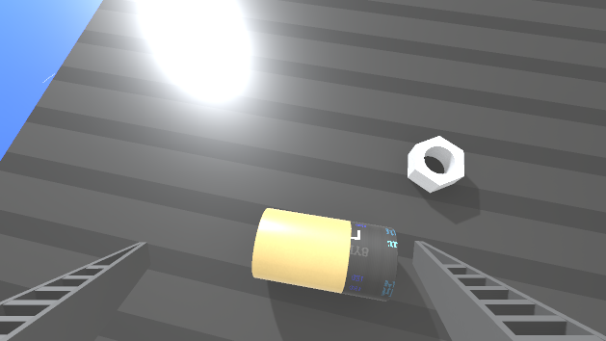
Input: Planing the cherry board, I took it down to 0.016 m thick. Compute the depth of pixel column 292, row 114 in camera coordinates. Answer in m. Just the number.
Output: 0.186
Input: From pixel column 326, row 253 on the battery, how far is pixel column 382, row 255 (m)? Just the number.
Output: 0.023
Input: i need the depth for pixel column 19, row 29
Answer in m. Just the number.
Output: 0.22
